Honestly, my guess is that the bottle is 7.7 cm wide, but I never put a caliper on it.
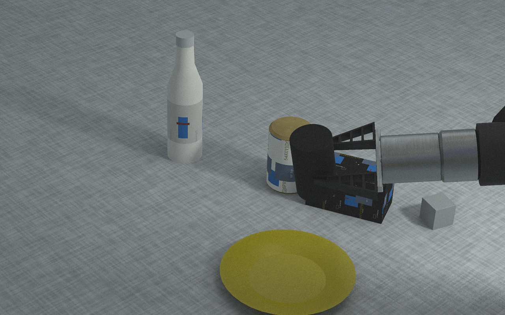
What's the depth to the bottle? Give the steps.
Actual size ≈ 5.9 cm
Edges: (167, 96), (202, 96)
Size in pixels = 202 − 167 = 35 px
Focal length ≈ 1030 px
Depth = focal length × actual size / size in pixels = 1030 × 5.9 / 35 = 173.6 cm
